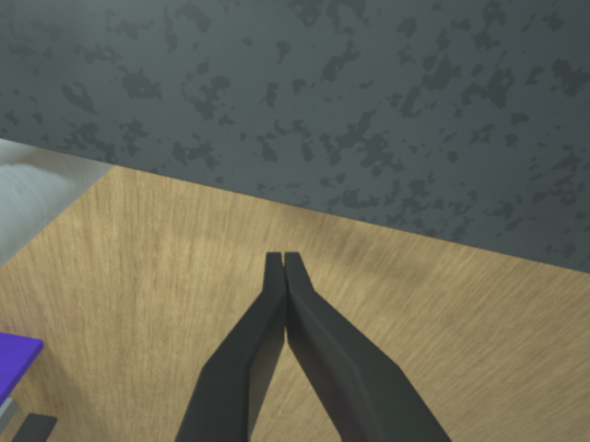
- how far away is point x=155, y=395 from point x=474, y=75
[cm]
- 190.6 cm.
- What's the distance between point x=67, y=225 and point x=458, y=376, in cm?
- 172.3 cm.
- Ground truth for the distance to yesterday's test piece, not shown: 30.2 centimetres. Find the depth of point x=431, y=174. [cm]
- 20.4 cm.
